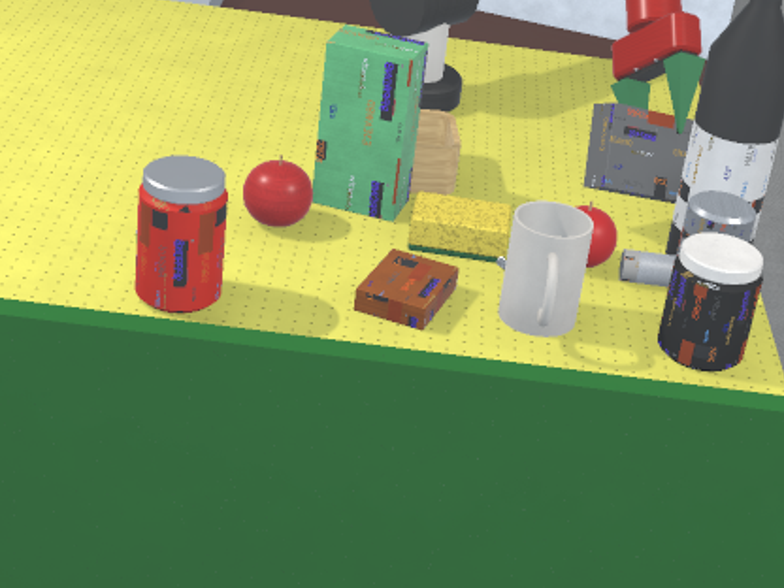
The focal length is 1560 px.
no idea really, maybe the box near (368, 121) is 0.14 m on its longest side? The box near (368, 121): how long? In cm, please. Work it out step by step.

Distance from the camera ≈ 161.8 cm
Edges: (356, 211), (379, 33)
Span in pixels = √((379 − 356)² + (211 − 33)²) = 179 px
Physical span = distance from the camera × span in pixels / focal length = 161.8 × 179 / 1560 = 18.6 cm
